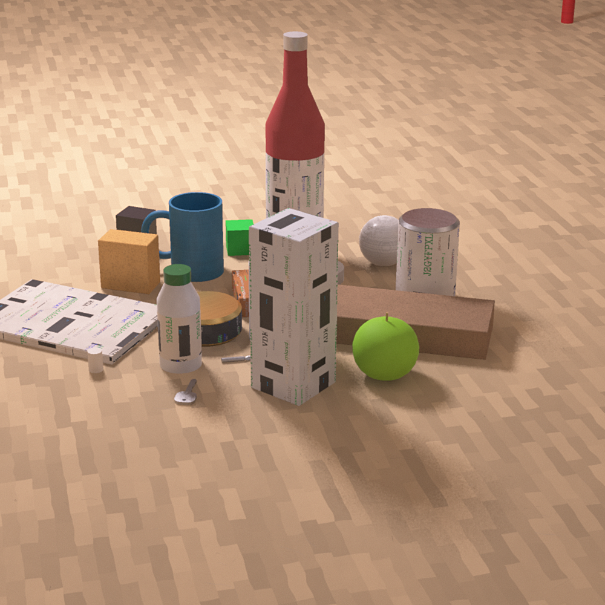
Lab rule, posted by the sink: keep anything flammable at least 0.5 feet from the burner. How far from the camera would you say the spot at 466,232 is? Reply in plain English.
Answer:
The depth is 6 feet.
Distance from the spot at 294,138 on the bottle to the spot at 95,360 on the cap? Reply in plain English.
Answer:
Somewhere around 1.3 feet.
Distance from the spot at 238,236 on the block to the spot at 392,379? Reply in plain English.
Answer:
The distance is about 1.3 feet.
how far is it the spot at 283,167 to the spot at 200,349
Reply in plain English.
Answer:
Close to 1 foot.
